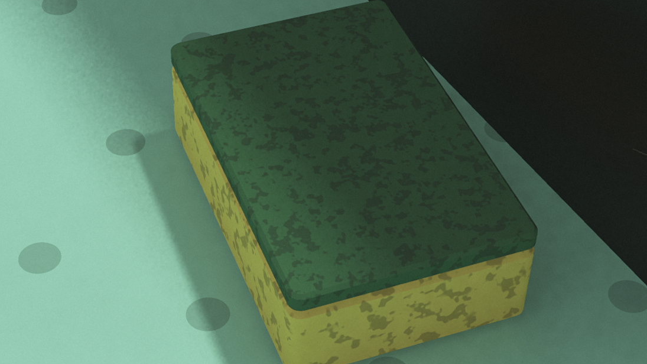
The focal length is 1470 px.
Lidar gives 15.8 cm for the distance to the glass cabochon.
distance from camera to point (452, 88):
45.1 cm
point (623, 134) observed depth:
38.1 cm
